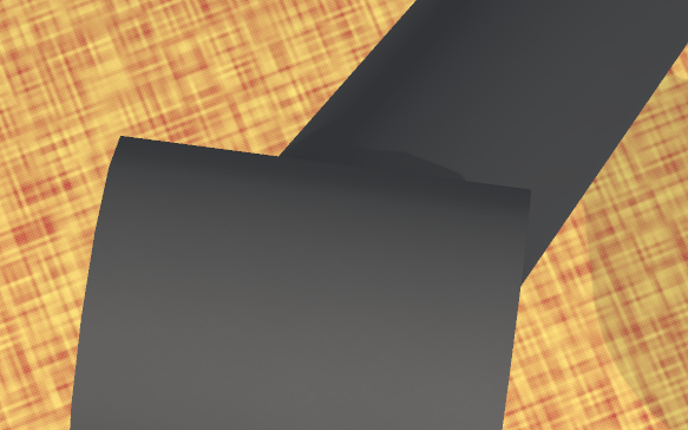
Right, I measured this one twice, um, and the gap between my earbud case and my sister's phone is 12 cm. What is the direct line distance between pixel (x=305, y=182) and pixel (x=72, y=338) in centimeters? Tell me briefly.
Somewhere around 39.1 cm.

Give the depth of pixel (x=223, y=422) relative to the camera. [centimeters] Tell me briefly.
Looks like 65.5 cm.

